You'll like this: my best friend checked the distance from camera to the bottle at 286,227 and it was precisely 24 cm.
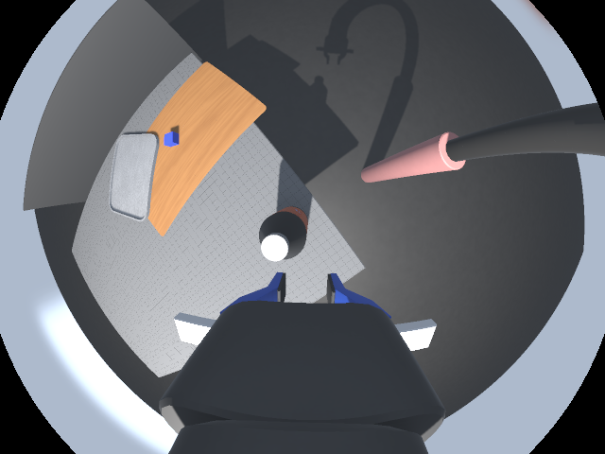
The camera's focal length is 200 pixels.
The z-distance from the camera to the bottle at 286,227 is 24 cm.
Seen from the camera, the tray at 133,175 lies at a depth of 39 cm.
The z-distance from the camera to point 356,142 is 104 cm.
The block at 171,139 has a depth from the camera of 35 cm.
